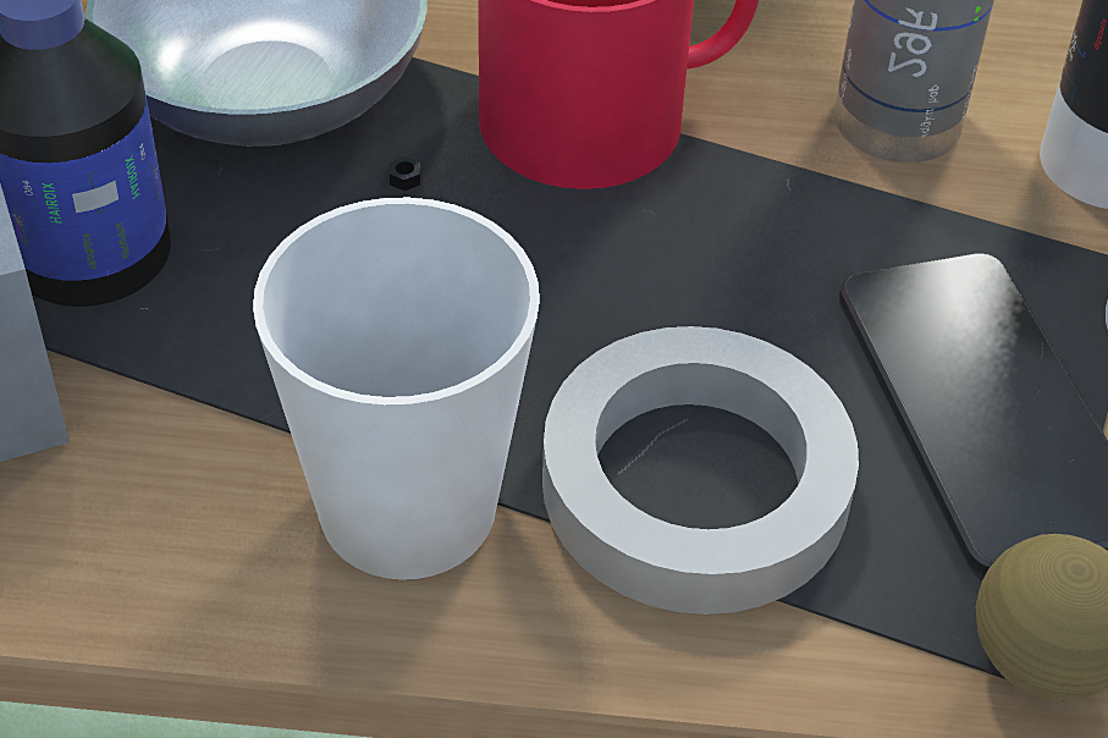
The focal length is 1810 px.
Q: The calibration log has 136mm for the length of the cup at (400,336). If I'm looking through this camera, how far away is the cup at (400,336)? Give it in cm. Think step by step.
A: Real size ≈ 13.6 cm (as stated)
Opposite edges: (363, 202), (476, 549)
Size in the image = √((476 - 363)² + (549 - 202)²) = 365 px
Distance = focal length × real size / size in the image = 1810 × 13.6 / 365 = 67.4 cm
